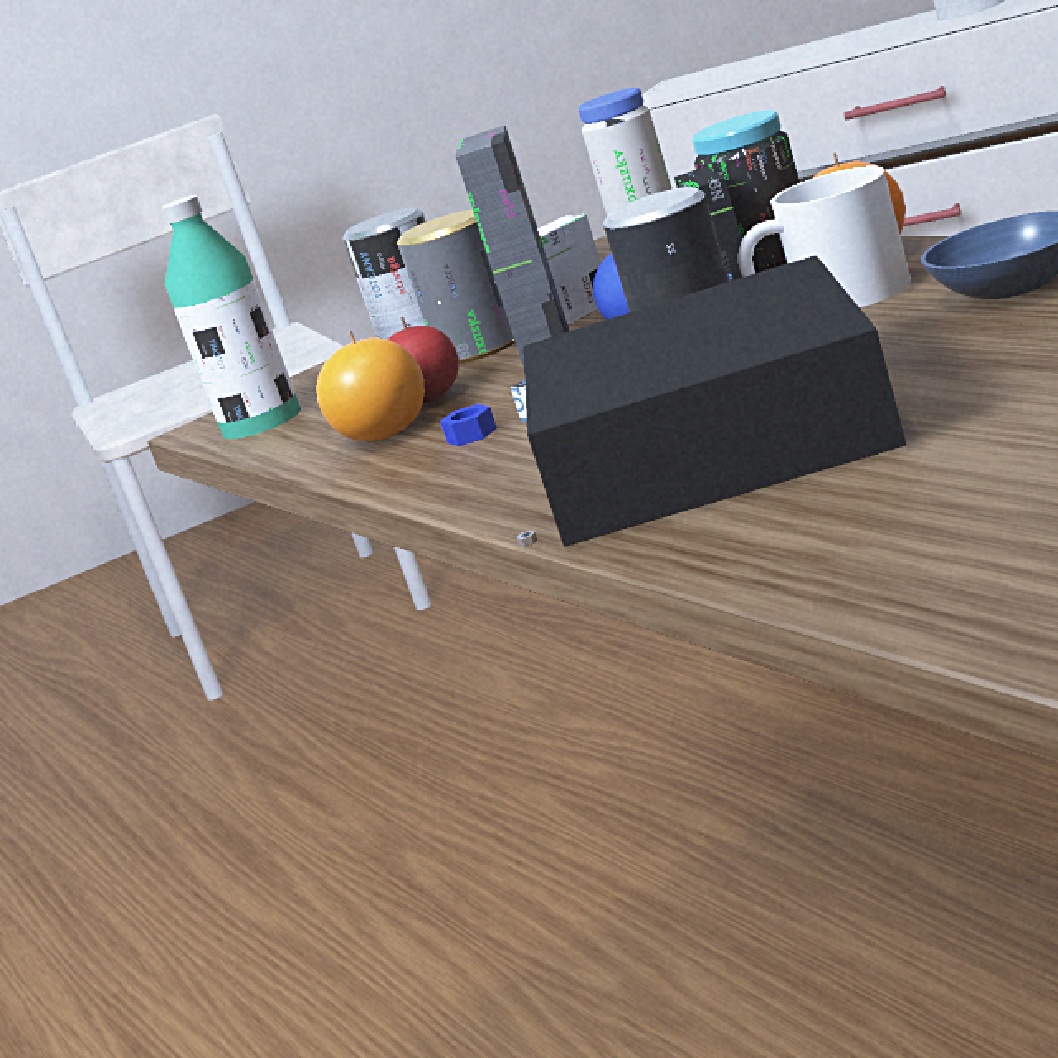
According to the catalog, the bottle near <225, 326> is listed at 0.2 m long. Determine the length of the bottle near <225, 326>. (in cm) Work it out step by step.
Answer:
Physical size ≈ 20.0 cm (given)
No estimate is needed, so the answer is 20.0 cm.
